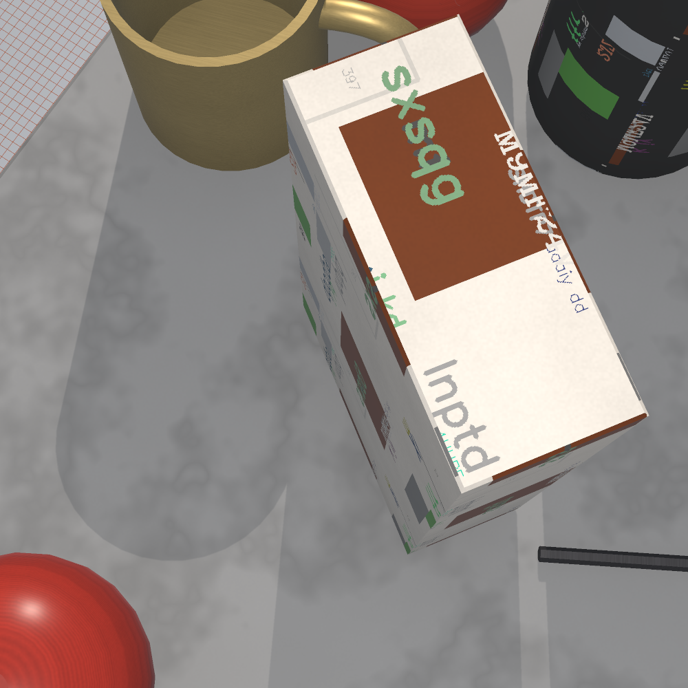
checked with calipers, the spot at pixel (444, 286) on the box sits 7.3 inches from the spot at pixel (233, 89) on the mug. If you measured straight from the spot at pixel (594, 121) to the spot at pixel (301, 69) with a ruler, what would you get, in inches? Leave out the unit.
4.5
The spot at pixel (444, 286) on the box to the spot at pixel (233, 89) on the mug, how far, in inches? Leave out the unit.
7.3
